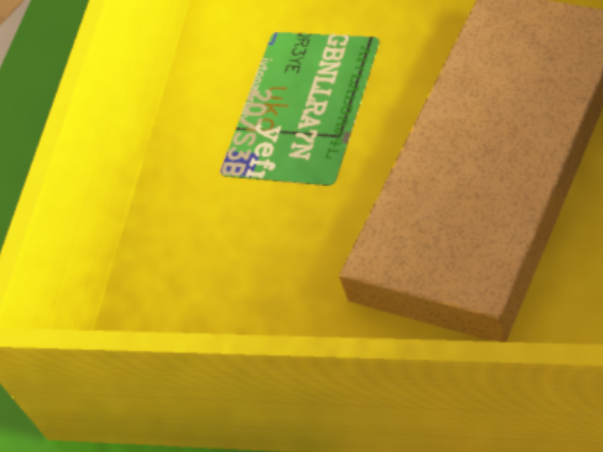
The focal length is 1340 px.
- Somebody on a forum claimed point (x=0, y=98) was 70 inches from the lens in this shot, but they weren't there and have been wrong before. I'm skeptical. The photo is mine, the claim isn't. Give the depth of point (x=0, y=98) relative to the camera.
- 25.8 inches
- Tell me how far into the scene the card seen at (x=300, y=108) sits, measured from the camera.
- 23.7 inches
